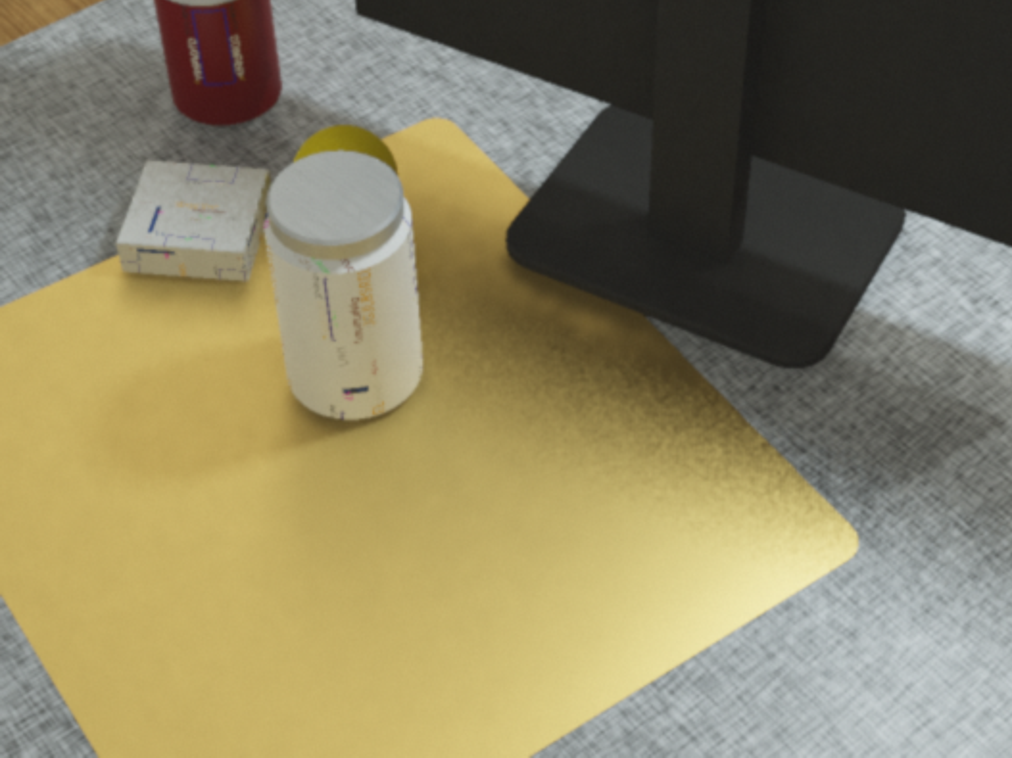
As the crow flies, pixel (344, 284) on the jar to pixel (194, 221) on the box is 20 centimetres.
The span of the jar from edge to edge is 8 centimetres.
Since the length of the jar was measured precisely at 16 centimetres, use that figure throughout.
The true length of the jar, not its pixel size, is 16 centimetres.
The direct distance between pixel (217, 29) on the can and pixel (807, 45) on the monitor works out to 39 centimetres.
